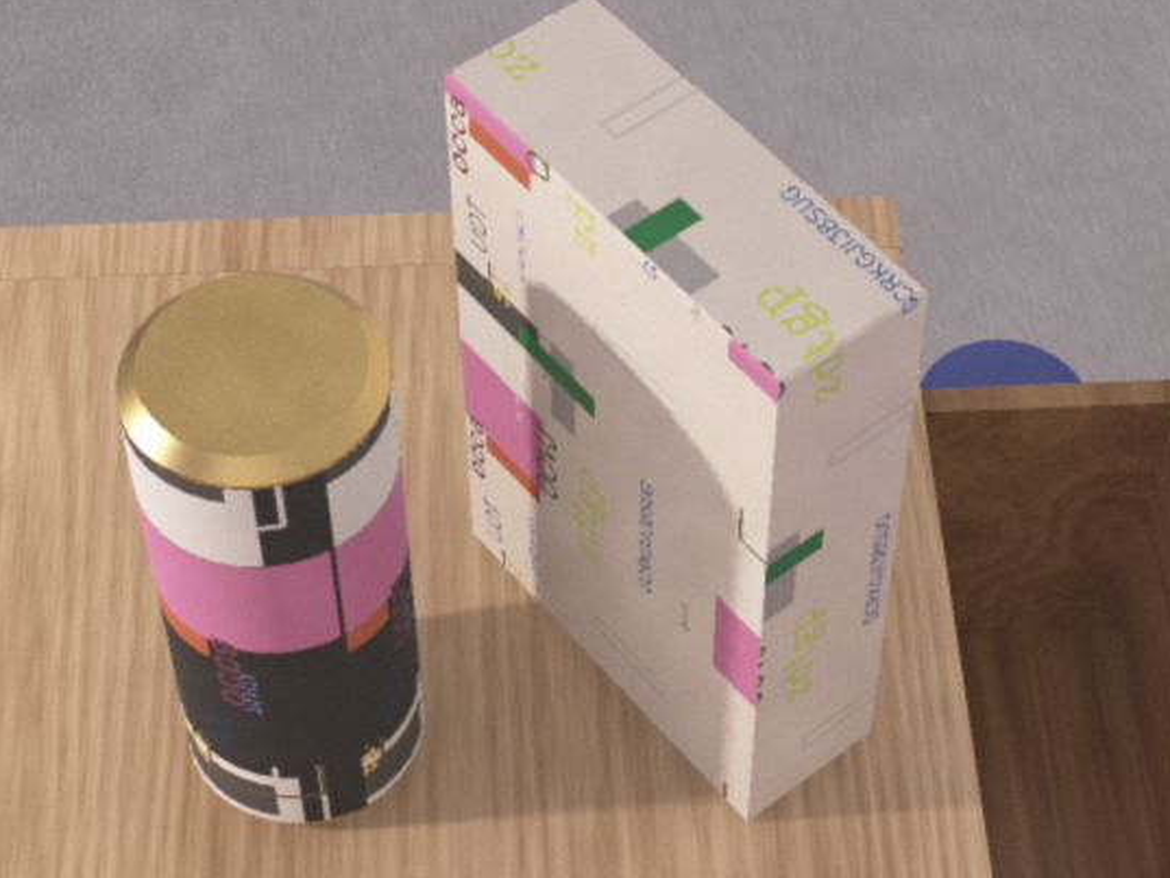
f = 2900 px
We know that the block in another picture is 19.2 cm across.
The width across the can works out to 5.2 cm.
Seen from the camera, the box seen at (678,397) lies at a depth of 56.2 cm.
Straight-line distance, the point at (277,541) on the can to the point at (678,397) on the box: 8.2 cm.
